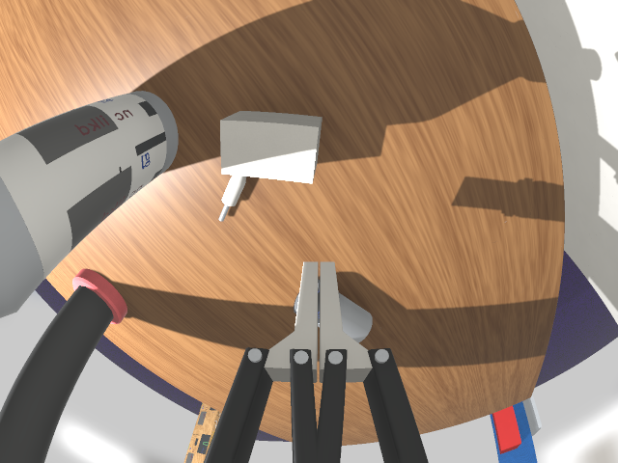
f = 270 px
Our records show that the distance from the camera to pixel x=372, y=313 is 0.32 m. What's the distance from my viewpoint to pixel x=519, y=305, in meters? Roughly 0.295 m
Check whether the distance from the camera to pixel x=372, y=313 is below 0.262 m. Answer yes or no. No
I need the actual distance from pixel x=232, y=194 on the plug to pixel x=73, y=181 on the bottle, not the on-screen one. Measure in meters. Roughly 0.137 m
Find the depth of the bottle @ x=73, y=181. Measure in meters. Roughly 0.107 m
